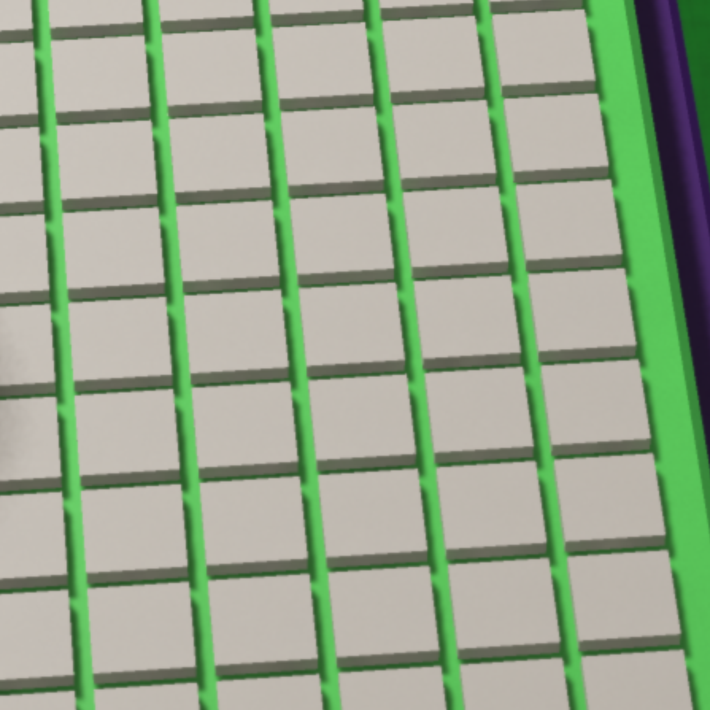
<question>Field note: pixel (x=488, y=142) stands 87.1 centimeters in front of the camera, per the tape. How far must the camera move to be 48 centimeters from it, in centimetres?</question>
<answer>39.1 centimeters</answer>
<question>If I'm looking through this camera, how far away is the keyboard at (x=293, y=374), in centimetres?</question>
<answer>approx. 84.3 centimeters</answer>
